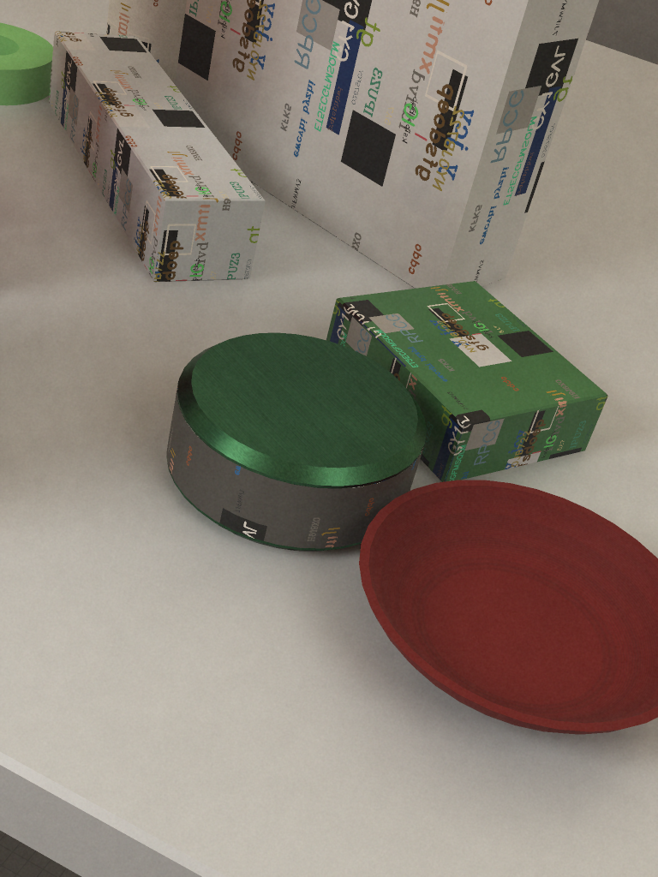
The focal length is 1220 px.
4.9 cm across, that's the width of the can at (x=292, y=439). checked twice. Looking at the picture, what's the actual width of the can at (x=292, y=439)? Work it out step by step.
Real span = 4.9 cm (given)
There's nothing to calculate: the width is 4.9 cm.
